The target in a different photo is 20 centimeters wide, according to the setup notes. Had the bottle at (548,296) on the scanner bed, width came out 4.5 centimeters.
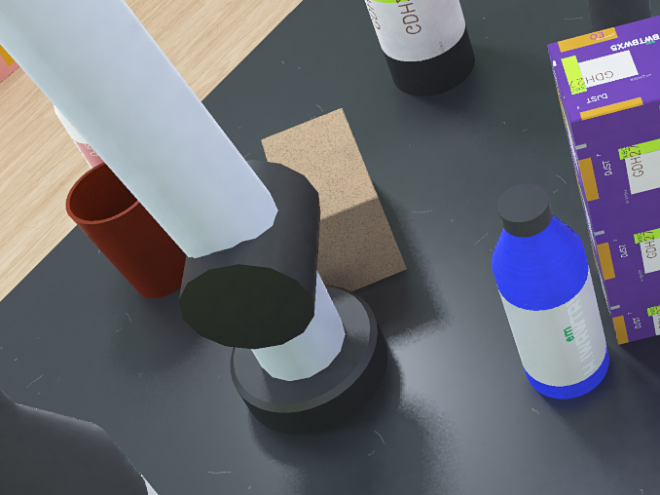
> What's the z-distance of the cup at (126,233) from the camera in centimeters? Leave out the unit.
67.7
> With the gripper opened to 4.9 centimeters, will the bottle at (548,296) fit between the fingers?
yes
